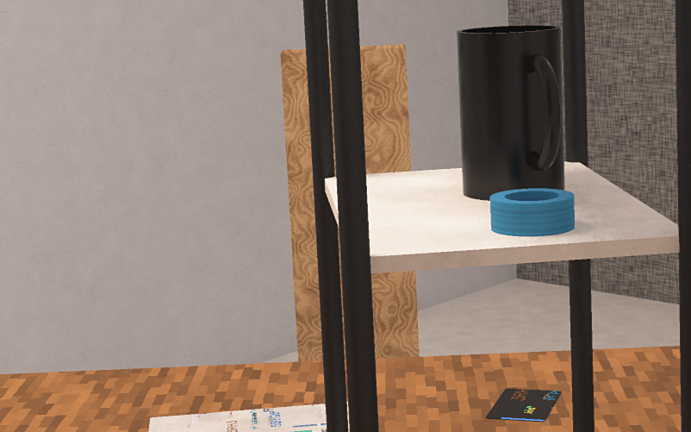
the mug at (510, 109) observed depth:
91.7 cm
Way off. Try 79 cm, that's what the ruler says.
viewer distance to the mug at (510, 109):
79 cm
